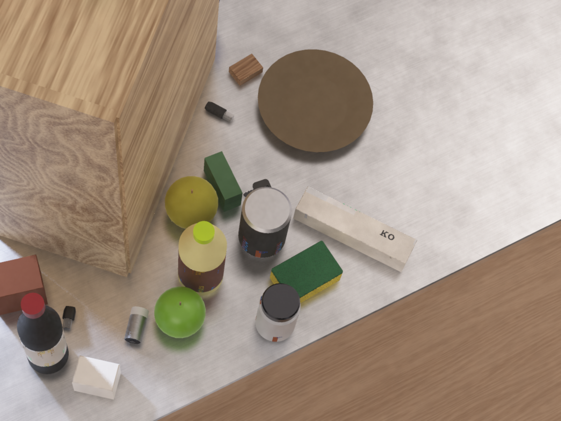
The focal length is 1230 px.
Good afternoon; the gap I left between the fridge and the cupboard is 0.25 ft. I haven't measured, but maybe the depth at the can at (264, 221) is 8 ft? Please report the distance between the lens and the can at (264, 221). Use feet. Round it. 6
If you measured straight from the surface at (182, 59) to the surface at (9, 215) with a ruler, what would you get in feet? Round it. 1
